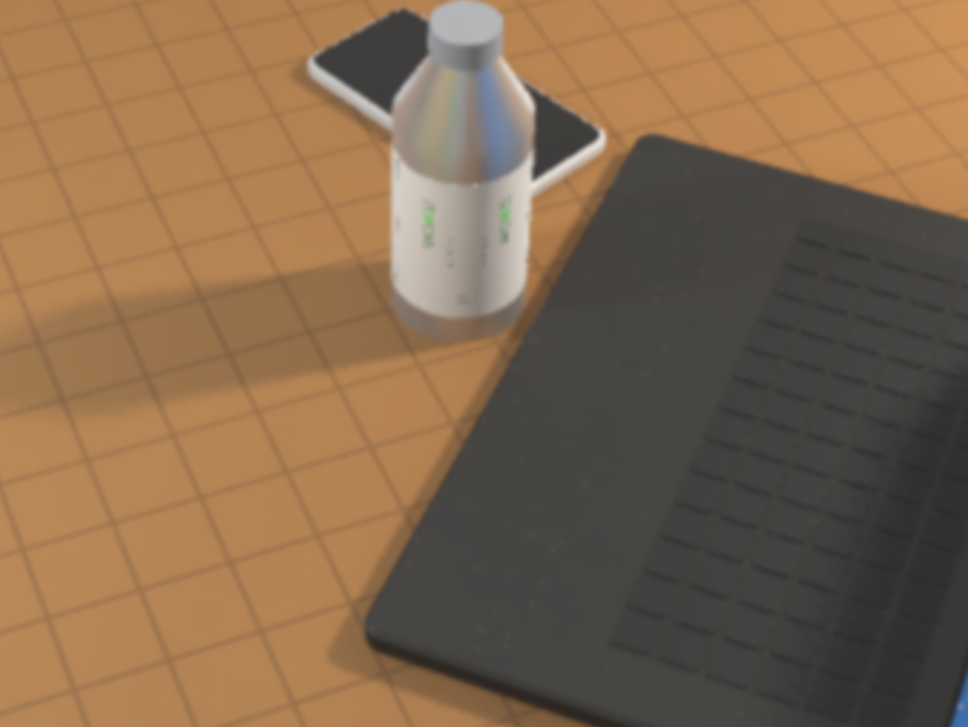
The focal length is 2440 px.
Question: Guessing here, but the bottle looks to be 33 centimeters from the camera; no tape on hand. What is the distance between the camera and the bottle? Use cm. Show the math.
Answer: Actual span ≈ 5.7 cm
Opposite edges: (392, 170), (529, 170)
Span in the image = 529 - 392 = 137 px
Distance = focal length · actual span / span in the image = 2440 · 5.7 / 137 = 101.5 cm
